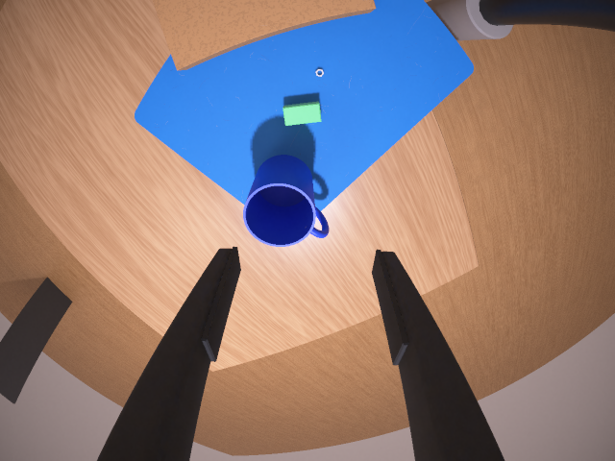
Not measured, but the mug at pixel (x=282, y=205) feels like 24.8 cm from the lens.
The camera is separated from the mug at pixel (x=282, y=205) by 43.5 cm.
